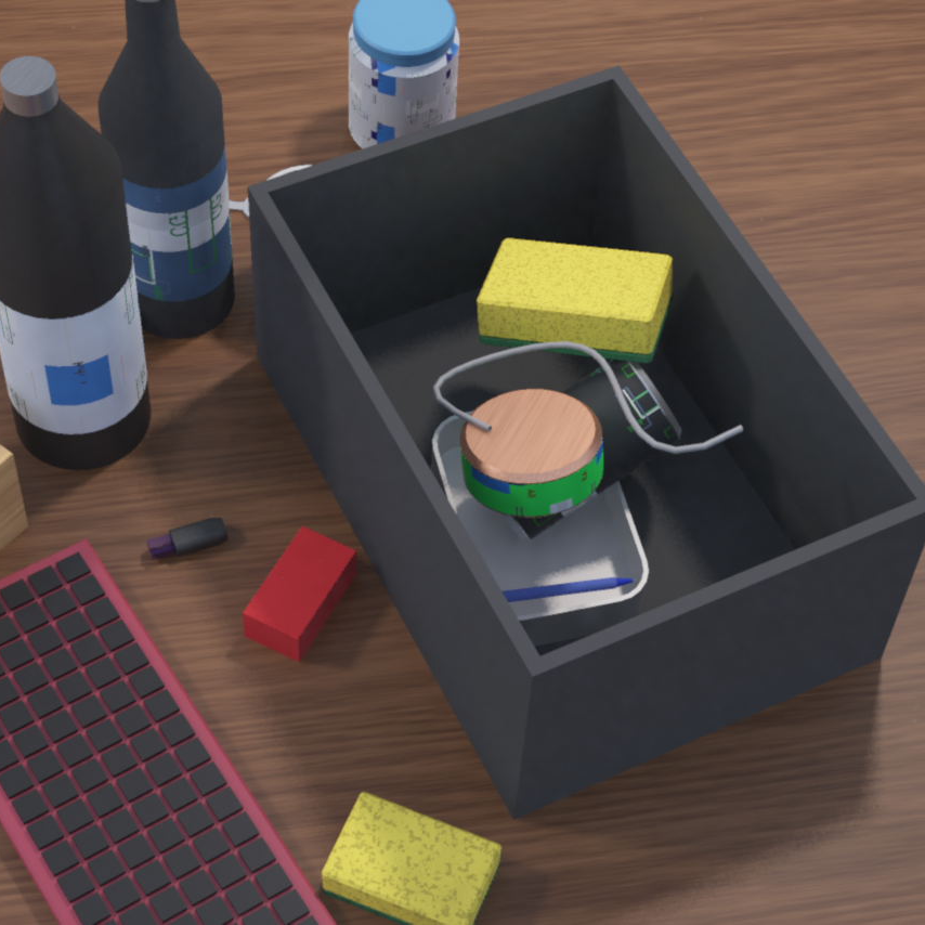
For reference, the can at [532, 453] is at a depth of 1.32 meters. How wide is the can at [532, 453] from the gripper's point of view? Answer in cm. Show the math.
Depth ~ 132.0 cm (given)
Opposite edges: (462, 458), (602, 448)
Size in the image = sqrt((602 - 462)**2 + (458 - 448)**2) = 140 px
Focal length ~ 2240 px
Real size = depth * size in the image / focal length = 132.0 * 140 / 2240 = 8.2 cm
